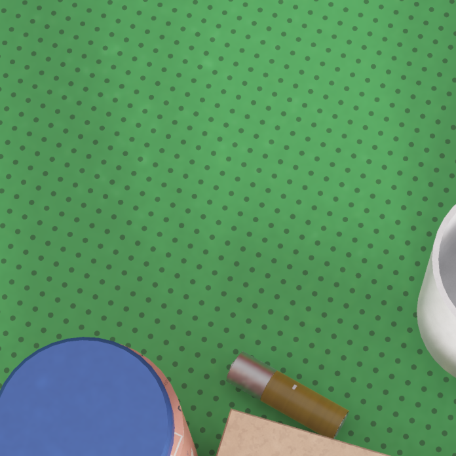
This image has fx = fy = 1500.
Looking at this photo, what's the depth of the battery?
~78 centimetres
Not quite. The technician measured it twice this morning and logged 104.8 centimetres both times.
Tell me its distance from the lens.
104.8 centimetres
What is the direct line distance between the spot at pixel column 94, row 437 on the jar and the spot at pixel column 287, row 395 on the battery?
~21.9 centimetres
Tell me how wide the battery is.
~2.3 centimetres
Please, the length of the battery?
~8.9 centimetres
